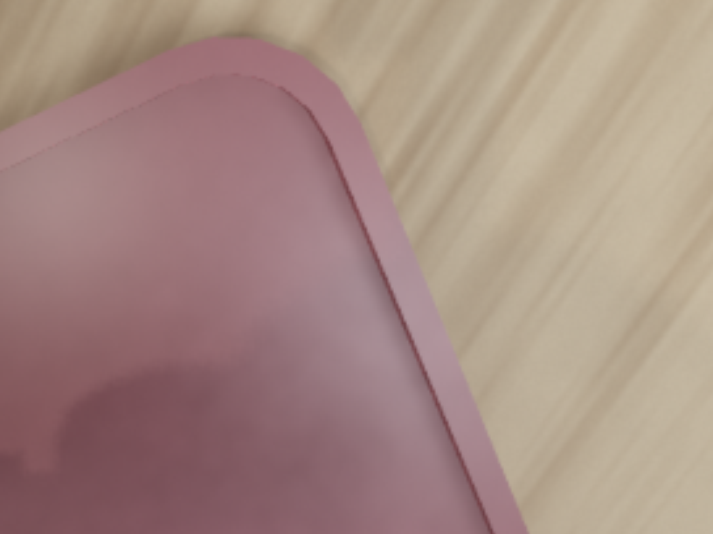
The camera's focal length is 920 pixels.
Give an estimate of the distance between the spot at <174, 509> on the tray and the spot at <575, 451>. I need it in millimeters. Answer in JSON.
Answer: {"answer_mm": 74}
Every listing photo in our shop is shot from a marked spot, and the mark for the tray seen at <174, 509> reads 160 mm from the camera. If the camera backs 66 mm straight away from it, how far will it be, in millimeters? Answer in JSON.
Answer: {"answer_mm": 226}
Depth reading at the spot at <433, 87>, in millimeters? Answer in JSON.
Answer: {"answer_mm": 156}
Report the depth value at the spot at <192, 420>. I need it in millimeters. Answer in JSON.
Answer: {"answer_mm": 157}
